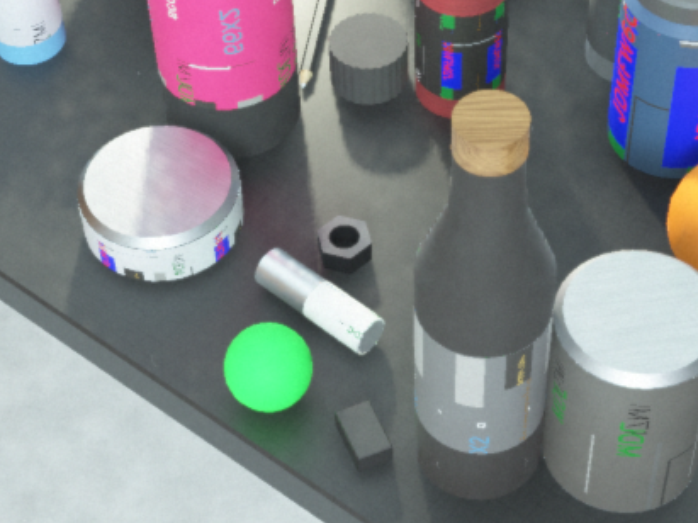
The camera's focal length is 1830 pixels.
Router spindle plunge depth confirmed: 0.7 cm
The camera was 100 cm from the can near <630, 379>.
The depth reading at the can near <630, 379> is 100 cm.
